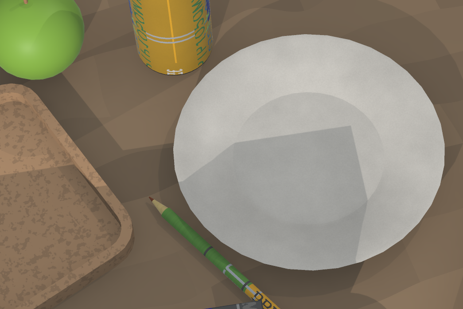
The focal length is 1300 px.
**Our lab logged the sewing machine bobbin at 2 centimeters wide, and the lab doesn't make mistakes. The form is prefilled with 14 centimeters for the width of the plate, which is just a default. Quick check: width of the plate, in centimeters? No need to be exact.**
18

